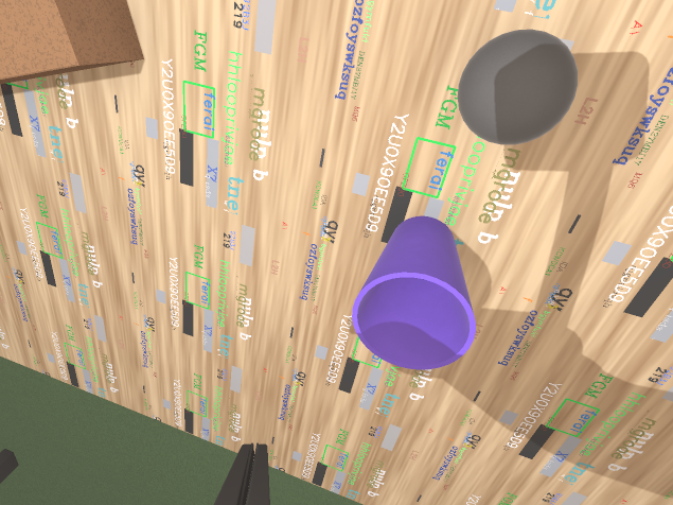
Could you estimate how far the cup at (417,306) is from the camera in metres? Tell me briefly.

Maybe 0.273m.

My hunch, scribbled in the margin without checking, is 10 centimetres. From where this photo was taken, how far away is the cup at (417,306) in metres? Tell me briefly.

Roughly 0.273m from the viewpoint.

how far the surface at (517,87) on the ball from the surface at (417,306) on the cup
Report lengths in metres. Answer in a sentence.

I get 0.146m.

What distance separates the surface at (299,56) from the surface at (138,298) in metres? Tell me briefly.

Looks like 0.3m.

